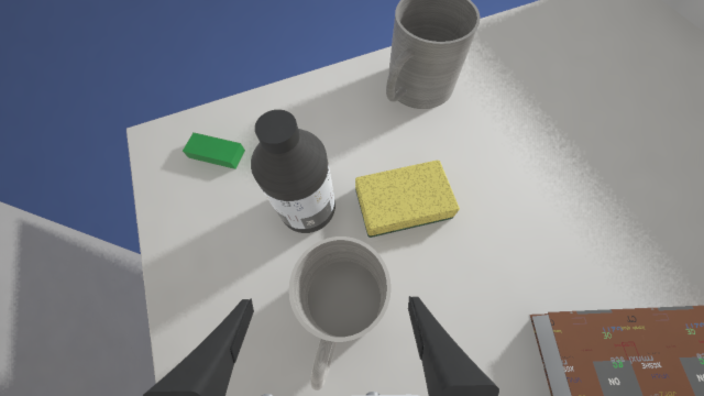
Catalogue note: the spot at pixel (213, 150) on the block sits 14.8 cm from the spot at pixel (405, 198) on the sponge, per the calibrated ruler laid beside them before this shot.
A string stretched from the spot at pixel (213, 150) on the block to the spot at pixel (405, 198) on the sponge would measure 14.8 cm.
